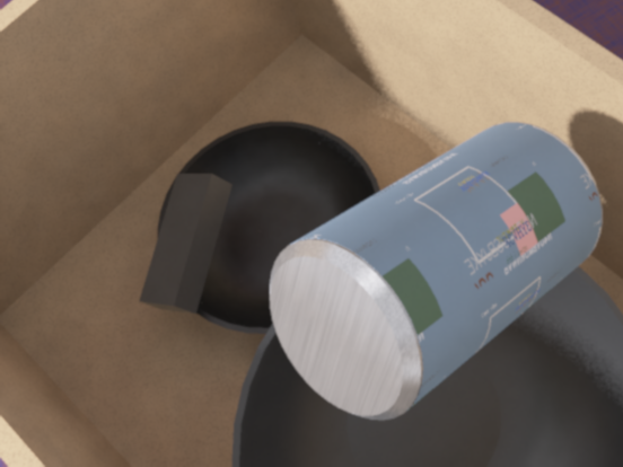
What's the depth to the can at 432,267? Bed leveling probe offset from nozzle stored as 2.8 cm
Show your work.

Physical size ≈ 6.3 cm
Edge pixels: (378, 193), (497, 333)
Size in the image = √((497 − 378)² + (333 − 193)²) = 184 px
Focal length ≈ 960 px
Distance = focal length × physical size / size in the image = 960 × 6.3 / 184 = 32.9 cm
